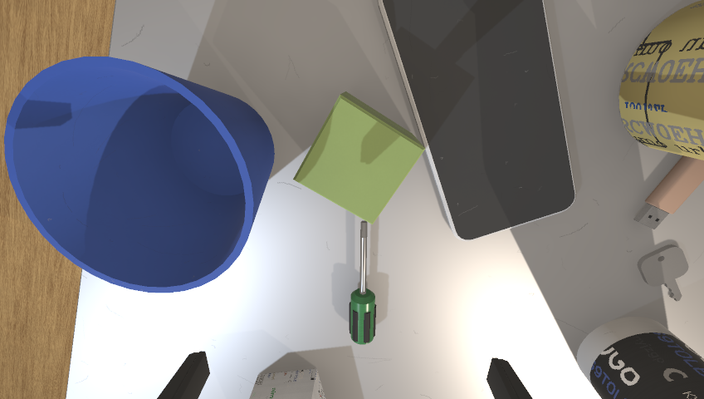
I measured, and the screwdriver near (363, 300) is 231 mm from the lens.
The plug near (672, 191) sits 201 mm from the camera.
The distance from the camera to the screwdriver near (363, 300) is 231 mm.
